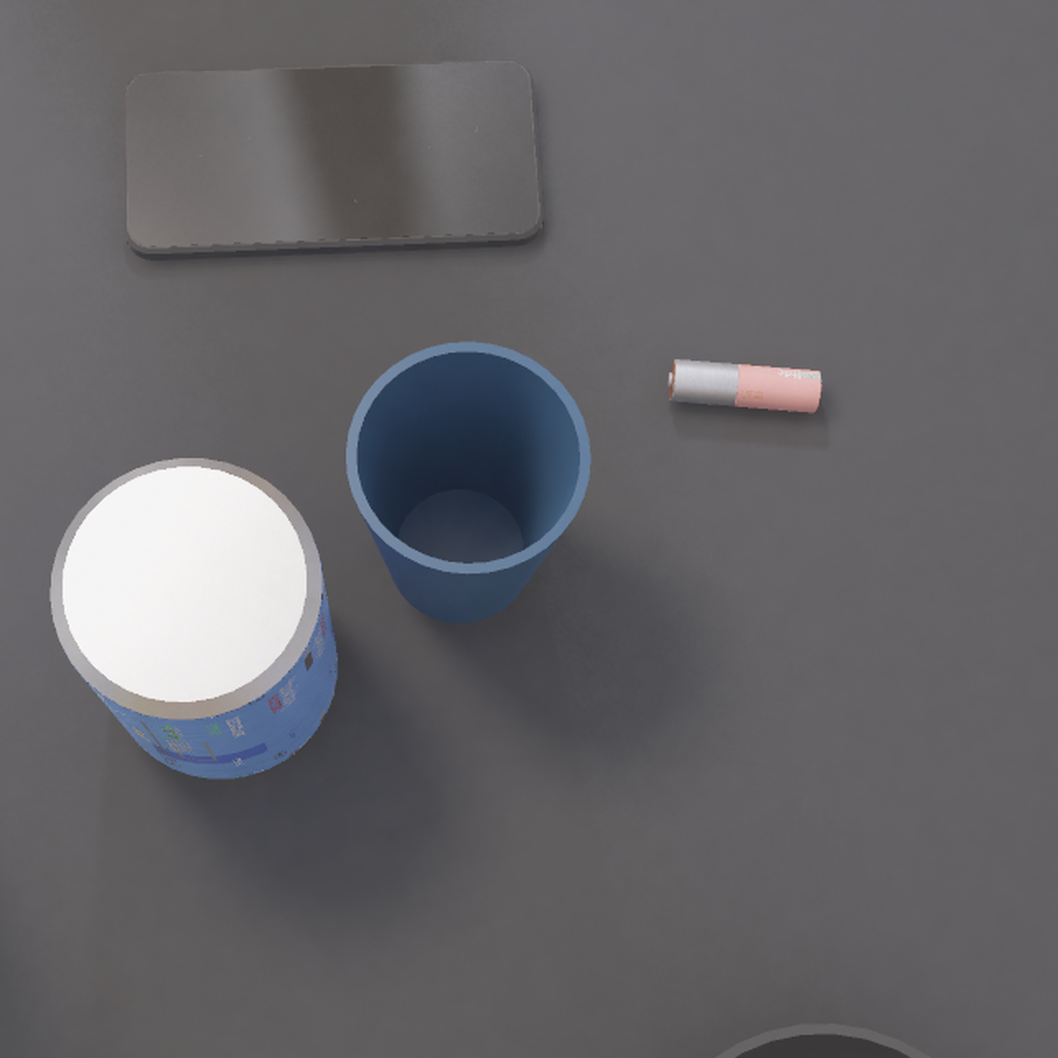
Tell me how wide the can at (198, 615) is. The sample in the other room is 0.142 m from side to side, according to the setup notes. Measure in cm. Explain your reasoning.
Distance from the camera: about 48.9 cm
Edges: (102, 700), (307, 529)
Span in pixels = sqrt((307 - 102)^2 + (700 - 529)^2) = 267 px
Focal length: about 1810 px
True span = distance from the camera * span in pixels / focal length = 48.9 * 267 / 1810 = 7.2 cm
